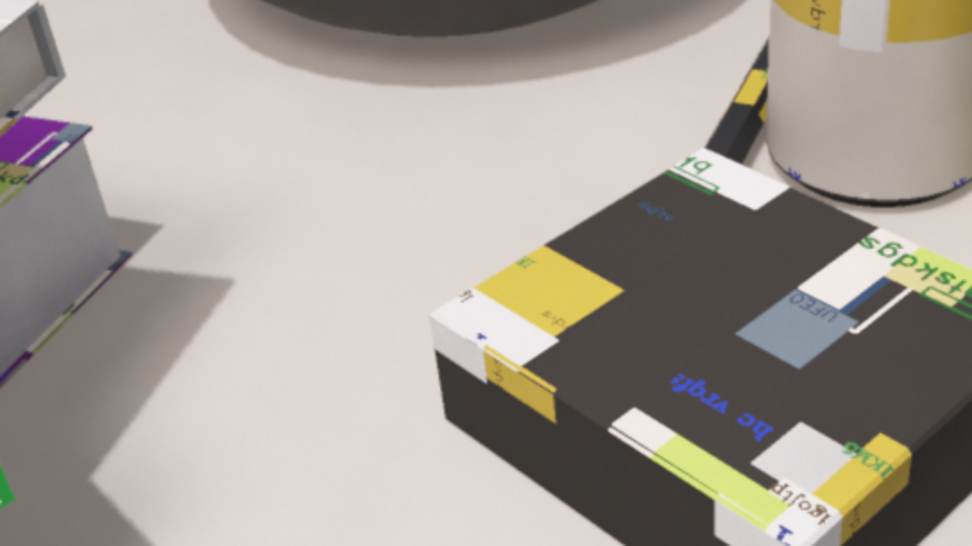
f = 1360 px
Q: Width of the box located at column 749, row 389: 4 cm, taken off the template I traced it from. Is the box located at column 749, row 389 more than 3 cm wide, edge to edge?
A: Yes.
